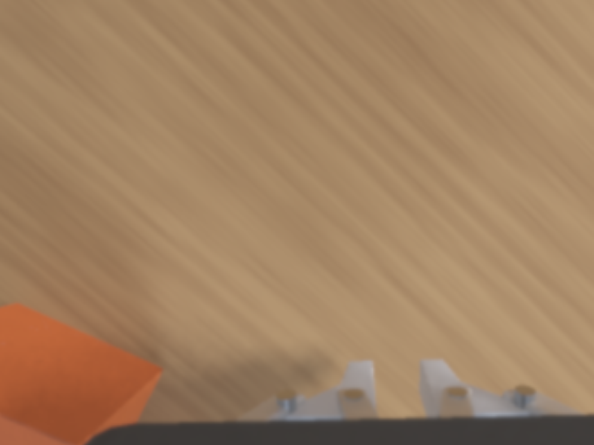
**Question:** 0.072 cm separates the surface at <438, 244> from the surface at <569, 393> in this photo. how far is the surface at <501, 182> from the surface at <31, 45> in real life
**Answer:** Roughly 0.156 m.

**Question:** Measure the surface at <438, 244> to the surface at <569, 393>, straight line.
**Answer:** Roughly 0.072 m. The 0.072 cm figure must have the wrong number or unit.

